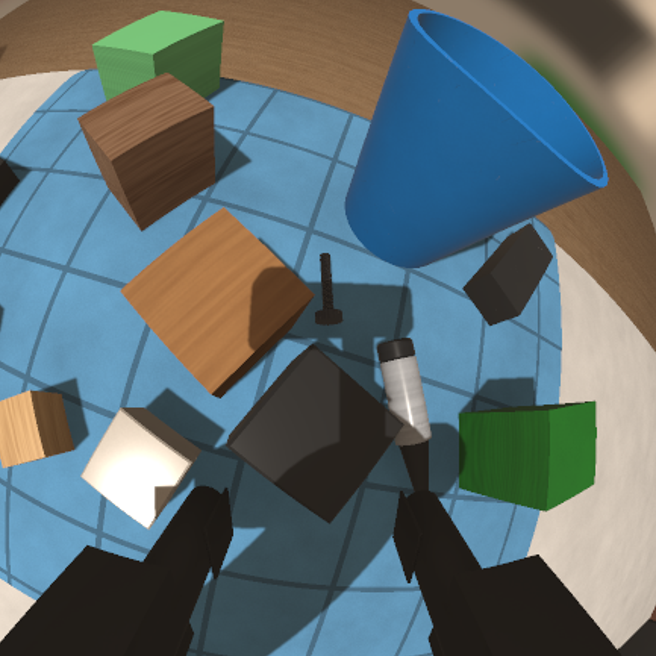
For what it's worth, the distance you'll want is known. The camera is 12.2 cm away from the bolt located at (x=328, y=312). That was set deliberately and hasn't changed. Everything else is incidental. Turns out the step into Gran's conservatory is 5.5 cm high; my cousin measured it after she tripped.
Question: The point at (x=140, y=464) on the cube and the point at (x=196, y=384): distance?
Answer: Roughly 4.1 cm

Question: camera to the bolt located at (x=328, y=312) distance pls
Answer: 12.2 cm

